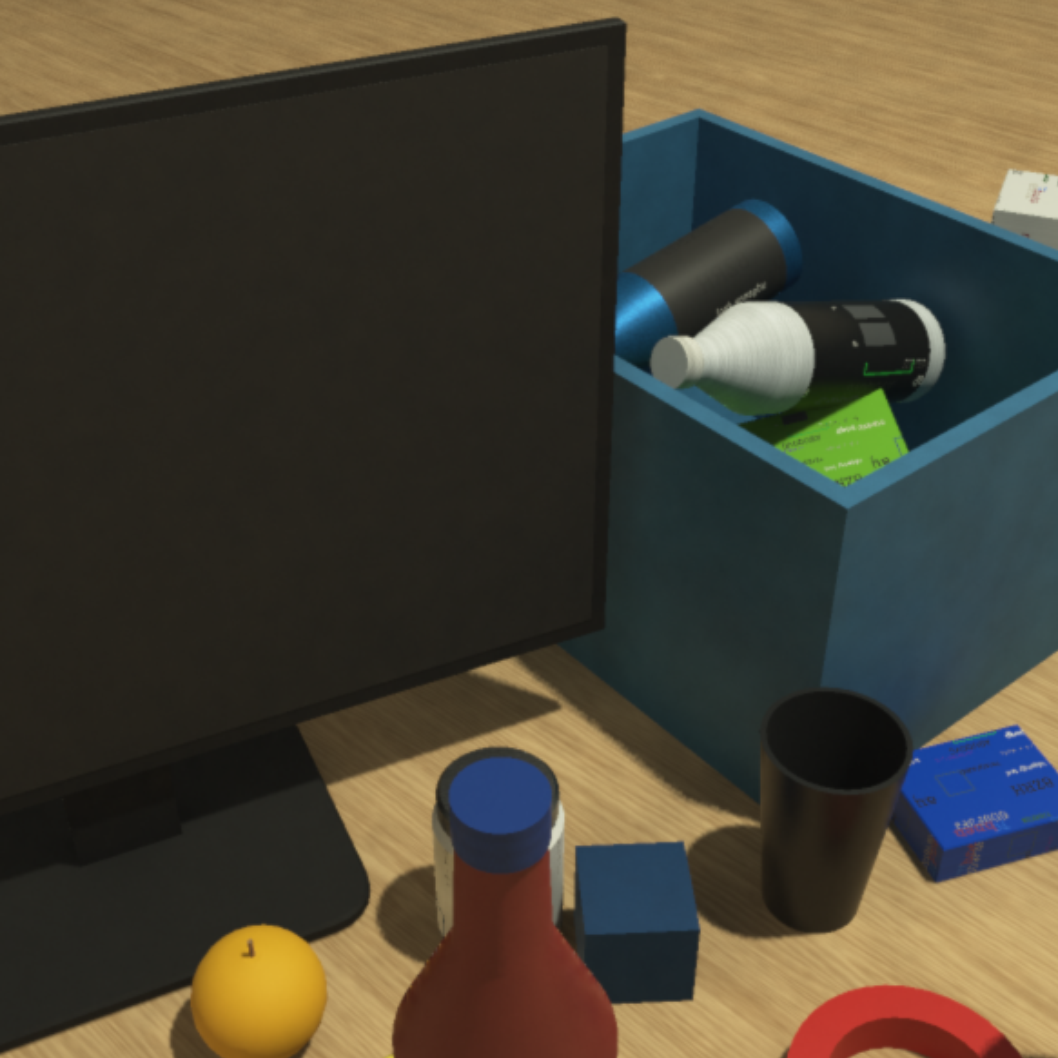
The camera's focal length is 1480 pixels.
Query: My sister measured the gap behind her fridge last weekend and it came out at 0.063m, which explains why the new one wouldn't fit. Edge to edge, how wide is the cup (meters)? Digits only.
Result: 0.063
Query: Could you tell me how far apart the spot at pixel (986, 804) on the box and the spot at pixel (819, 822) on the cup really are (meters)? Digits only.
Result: 0.143
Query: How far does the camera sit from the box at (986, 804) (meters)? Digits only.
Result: 0.787
